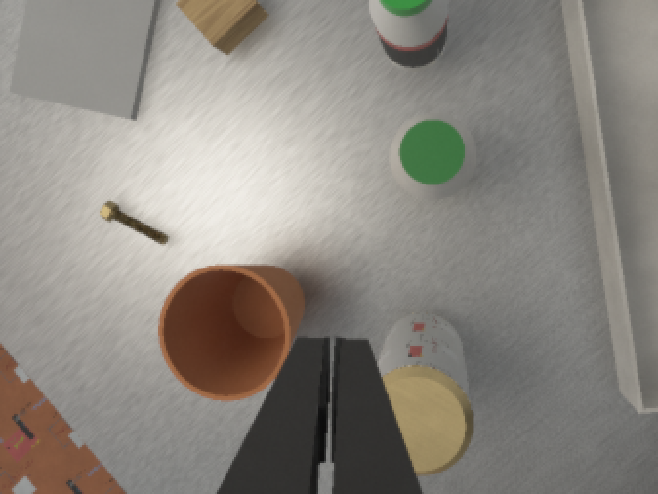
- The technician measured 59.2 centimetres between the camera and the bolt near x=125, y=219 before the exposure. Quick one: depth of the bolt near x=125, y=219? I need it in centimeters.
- 59.2 centimetres.
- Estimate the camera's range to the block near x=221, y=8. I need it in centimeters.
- Roughly 52.7 centimetres.
